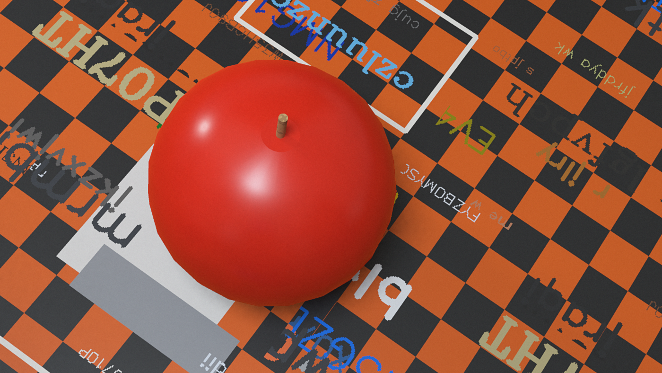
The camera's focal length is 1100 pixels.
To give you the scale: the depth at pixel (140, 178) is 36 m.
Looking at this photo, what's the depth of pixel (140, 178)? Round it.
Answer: 36 m can't be right. It looks like about 36 cm.
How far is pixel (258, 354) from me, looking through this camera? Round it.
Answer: 34 cm
